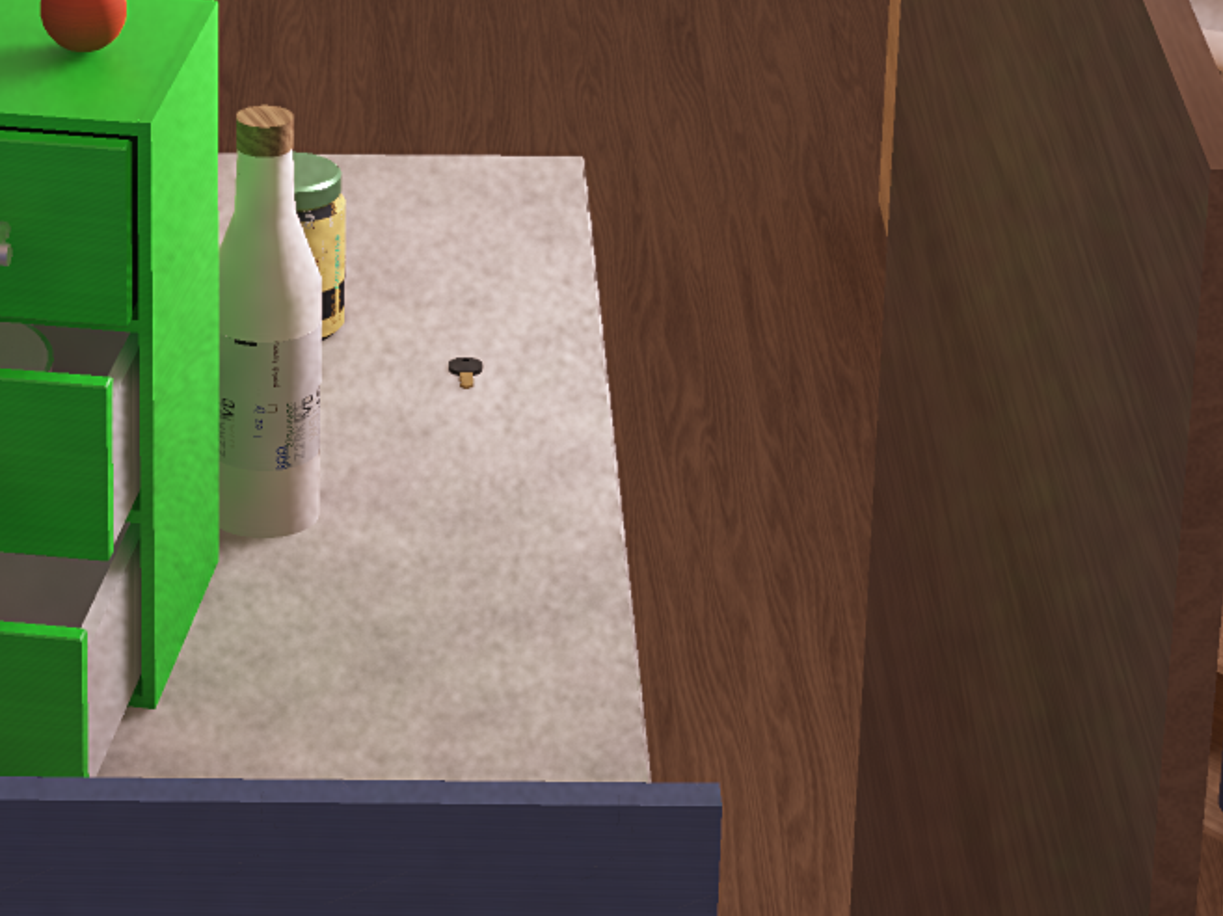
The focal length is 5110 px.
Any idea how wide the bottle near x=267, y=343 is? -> Approximately 0.05 m
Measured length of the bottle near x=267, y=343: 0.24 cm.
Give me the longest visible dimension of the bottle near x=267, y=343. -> It looks closer to 0.24 m, so I'd double-check that 0.24 cm.
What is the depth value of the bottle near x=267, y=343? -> Approximately 2.68 m
